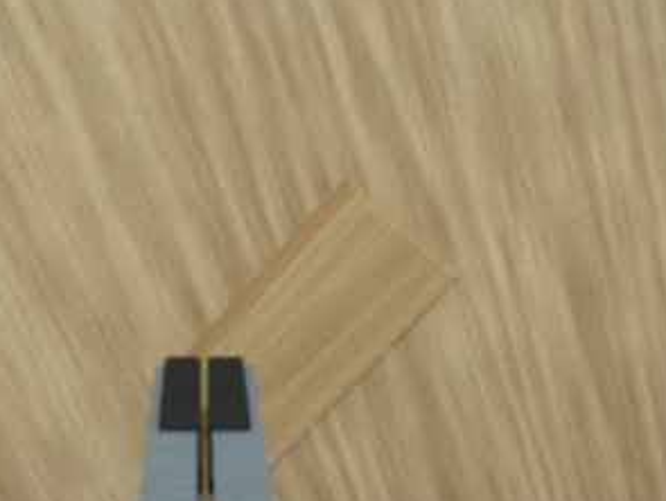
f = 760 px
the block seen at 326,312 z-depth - 6.6 inches.
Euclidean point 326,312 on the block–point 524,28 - 2.9 inches.
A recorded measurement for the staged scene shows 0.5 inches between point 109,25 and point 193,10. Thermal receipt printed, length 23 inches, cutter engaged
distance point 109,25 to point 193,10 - 0.5 inches.
